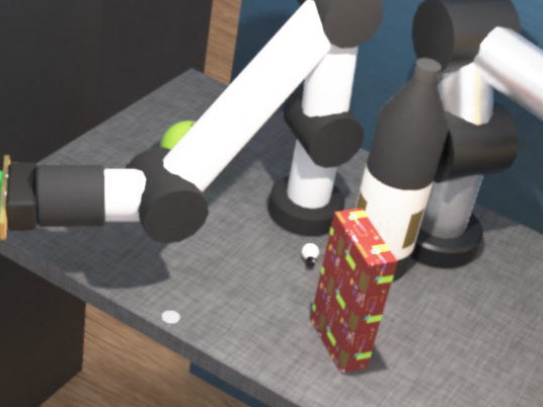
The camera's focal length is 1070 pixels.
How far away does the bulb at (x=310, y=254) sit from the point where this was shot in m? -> 1.42 metres
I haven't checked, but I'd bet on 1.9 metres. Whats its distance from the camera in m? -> 1.42 metres
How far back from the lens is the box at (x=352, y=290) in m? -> 1.22 metres
